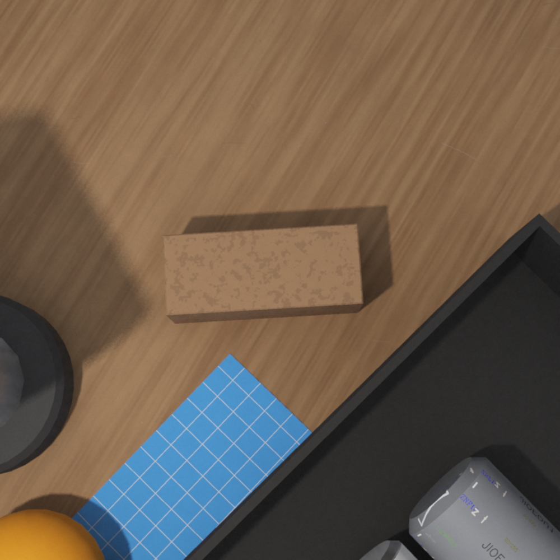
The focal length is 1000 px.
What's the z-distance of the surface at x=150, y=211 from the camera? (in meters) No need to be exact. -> 0.62 meters.
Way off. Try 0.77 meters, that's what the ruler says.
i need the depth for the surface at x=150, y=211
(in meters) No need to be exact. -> 0.77 meters.
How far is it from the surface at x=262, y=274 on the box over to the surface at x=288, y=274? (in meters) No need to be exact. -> 0.02 meters.
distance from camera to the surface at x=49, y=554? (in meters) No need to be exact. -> 0.65 meters.
